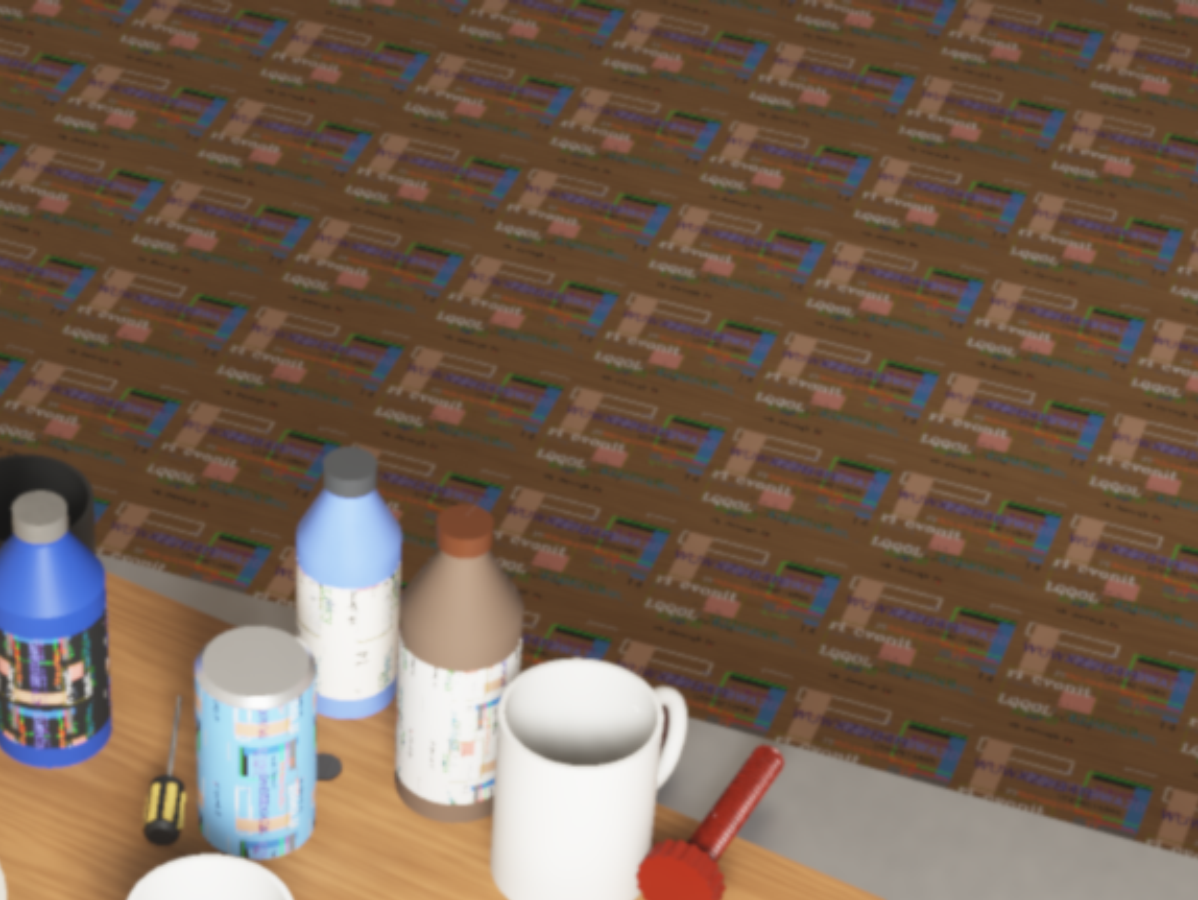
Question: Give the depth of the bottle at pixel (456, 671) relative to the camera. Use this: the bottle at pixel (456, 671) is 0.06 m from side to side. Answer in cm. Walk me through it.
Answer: True size = 6.0 cm, as given
Endpoints: (400, 661), (519, 665)
Apparent size = sqrt((519 - 400)^2 + (665 - 661)^2) = 119 px
Focal length ≈ 3670 px
Depth = focal length * true size / apparent size = 3670 * 6.0 / 119 = 185.0 cm
